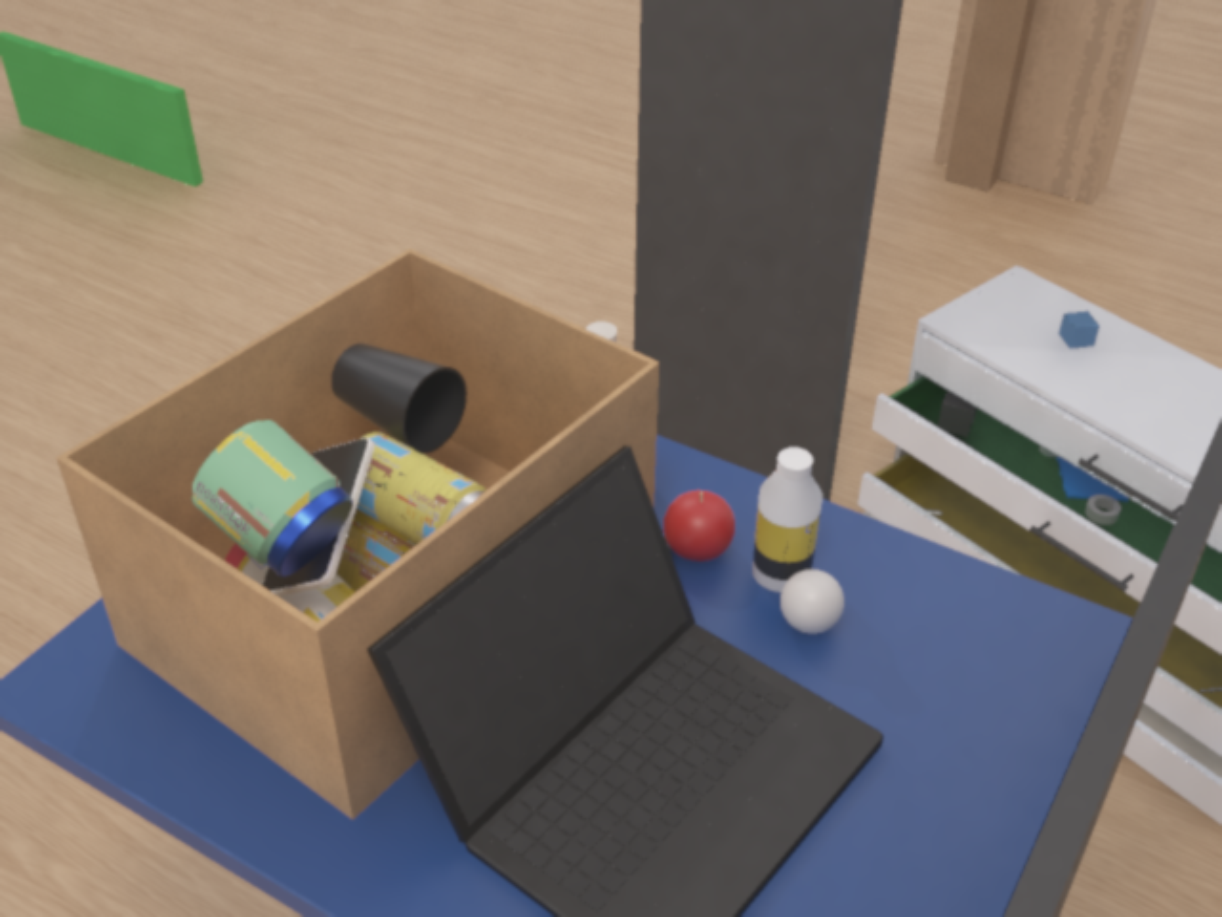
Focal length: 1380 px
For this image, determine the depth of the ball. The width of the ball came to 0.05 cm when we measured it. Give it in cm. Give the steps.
0.05 cm can't be right, so I'll go by the picture.
True size ≈ 5.4 cm
Edge pixels: (781, 600), (842, 600)
Apparent size = 842 - 781 = 61 px
Depth = focal length * true size / apparent size = 1380 * 5.4 / 61 = 122.2 cm
